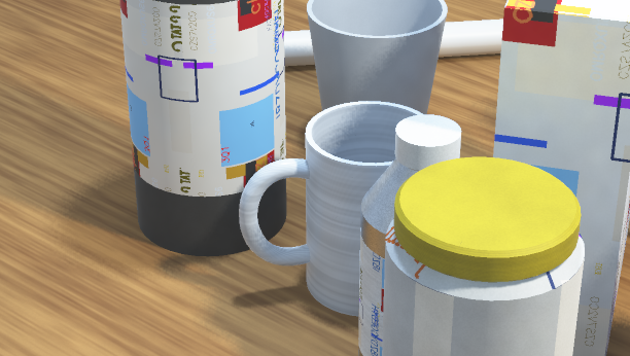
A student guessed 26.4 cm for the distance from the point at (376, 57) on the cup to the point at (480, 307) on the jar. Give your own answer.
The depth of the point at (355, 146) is 77 cm.
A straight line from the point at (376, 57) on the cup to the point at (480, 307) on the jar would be 30.8 cm long.
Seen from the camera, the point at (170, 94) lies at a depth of 74.8 cm.
